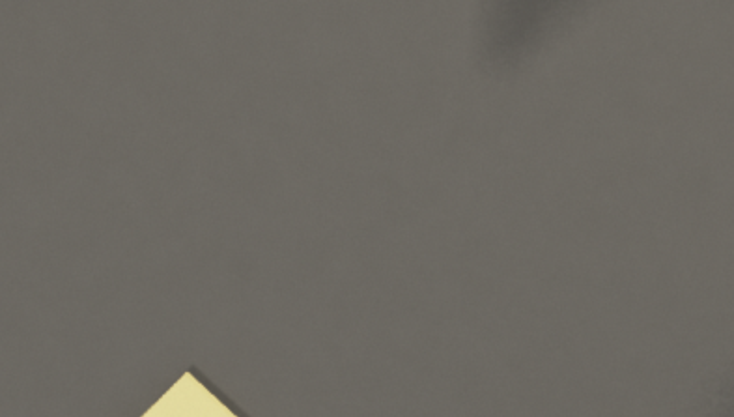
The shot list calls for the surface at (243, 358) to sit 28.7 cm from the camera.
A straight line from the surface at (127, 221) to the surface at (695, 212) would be 10.5 cm long.
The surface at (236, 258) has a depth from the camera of 20.3 cm.
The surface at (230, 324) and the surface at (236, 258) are 1.3 cm apart.
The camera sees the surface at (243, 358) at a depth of 20.6 cm.
